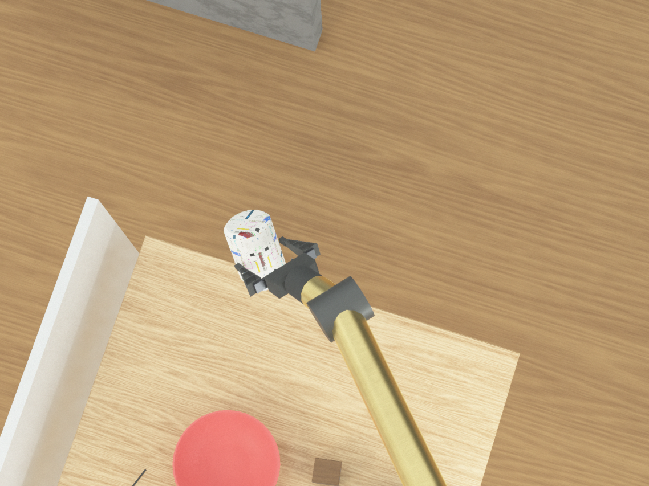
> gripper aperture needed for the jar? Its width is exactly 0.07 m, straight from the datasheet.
0.07 m wide.
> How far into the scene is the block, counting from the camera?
Depth: 2.34 m.
